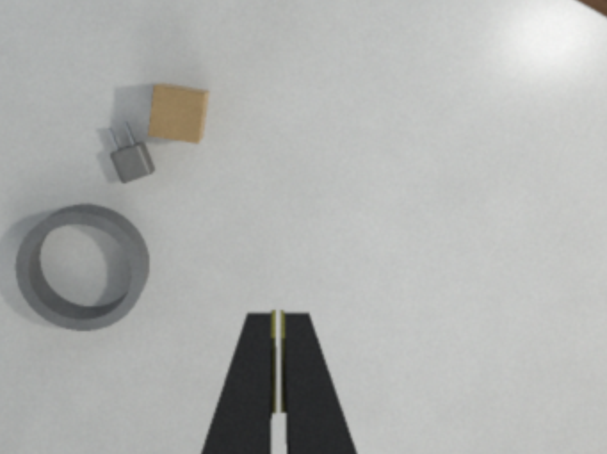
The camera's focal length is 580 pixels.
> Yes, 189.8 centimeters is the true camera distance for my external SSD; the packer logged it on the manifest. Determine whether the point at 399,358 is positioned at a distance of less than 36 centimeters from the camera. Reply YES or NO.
NO.
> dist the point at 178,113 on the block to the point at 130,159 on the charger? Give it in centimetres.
5.6
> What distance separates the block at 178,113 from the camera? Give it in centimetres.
39.1
